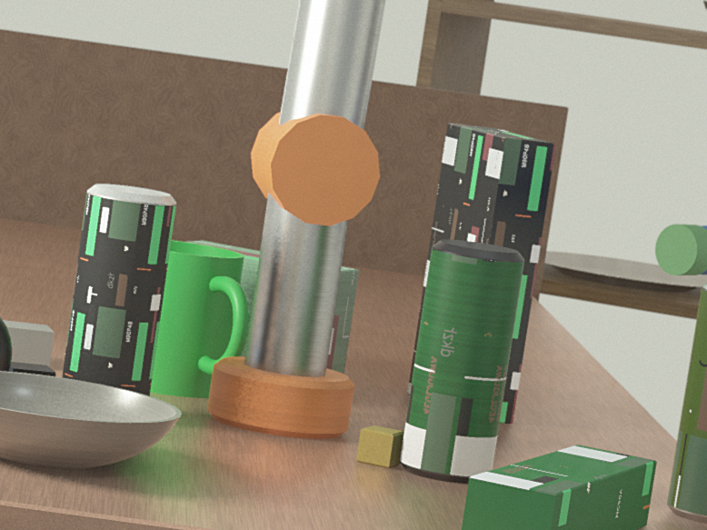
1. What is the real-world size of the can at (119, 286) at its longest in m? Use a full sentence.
The true length of the can at (119, 286), not its pixel size, is 0.12 m.
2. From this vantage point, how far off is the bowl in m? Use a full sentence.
The bowl is at a depth of 1.65 m.
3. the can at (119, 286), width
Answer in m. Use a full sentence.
The can at (119, 286) measures 0.05 m across.
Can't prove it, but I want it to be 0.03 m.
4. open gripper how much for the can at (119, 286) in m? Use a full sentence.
The true width of the can at (119, 286) is 0.05 m.
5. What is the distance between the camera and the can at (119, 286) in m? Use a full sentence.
The camera sees the can at (119, 286) at a depth of 1.86 m.
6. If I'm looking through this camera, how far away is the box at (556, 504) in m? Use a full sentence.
Relative to the camera, the box at (556, 504) sits at a depth of 1.6 m.
